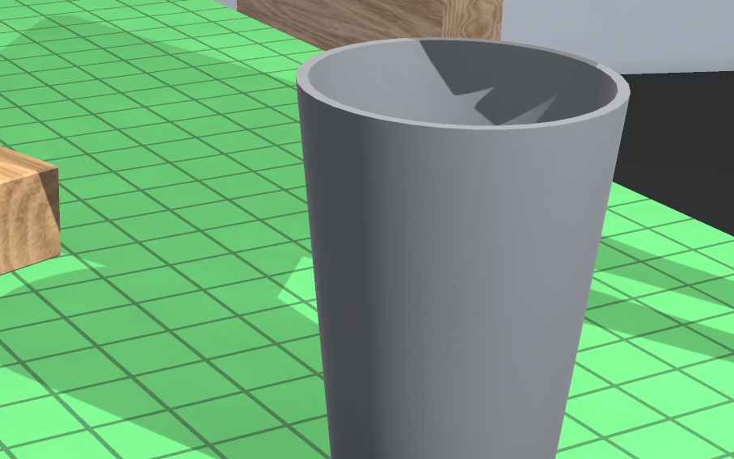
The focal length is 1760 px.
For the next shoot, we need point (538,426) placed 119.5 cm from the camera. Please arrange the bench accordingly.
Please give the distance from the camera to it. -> Roughly 44.2 cm from the viewpoint.
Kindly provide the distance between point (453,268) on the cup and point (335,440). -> About 6.9 cm, straight-line.
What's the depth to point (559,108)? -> It's about 46.2 cm away.
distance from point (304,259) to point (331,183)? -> Somewhere around 20.7 cm.
